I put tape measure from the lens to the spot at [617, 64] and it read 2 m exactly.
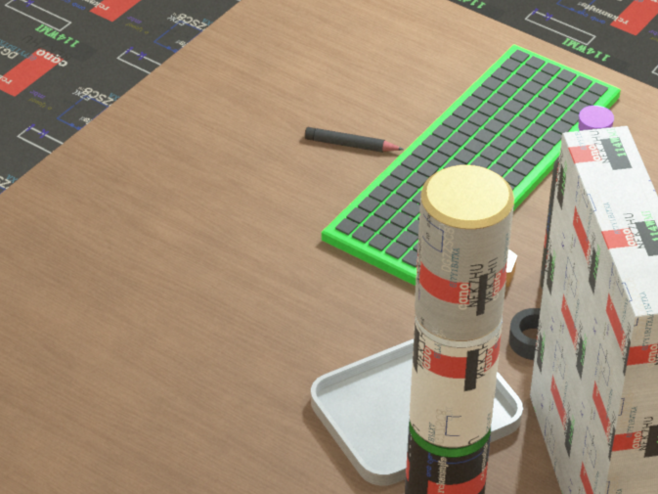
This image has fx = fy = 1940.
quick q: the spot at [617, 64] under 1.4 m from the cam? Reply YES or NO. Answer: NO
